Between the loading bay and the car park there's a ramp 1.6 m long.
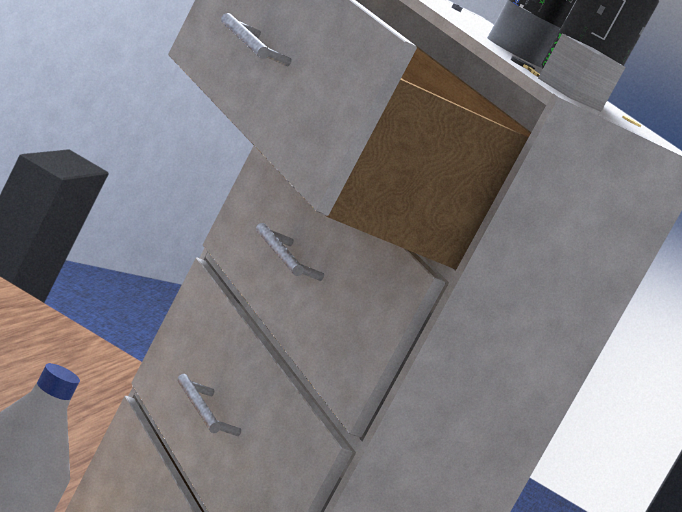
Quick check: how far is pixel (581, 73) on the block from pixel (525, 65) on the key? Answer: 0.08 m
